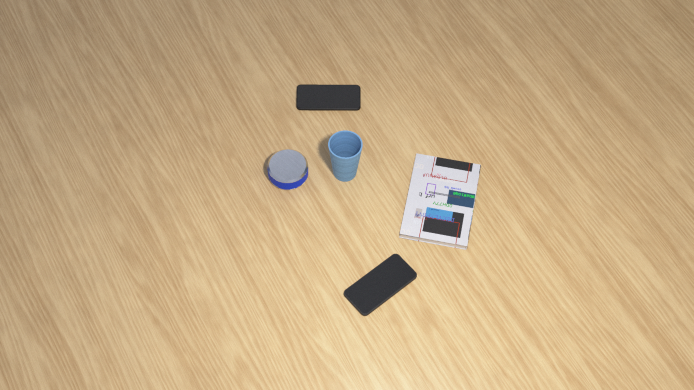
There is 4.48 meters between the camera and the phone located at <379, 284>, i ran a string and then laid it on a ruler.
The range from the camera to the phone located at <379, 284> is 4.48 meters.
